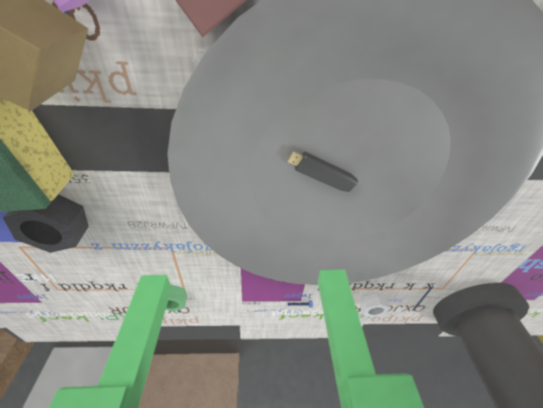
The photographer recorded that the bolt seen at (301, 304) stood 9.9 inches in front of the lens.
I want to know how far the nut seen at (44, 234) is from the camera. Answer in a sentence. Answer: The z-distance from the camera to the nut seen at (44, 234) is 6.6 inches.
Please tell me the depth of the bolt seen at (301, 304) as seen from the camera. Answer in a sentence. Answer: The bolt seen at (301, 304) is at a depth of 9.9 inches.
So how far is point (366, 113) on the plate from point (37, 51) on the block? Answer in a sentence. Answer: The straight-line distance between point (366, 113) on the plate and point (37, 51) on the block is 4.9 inches.
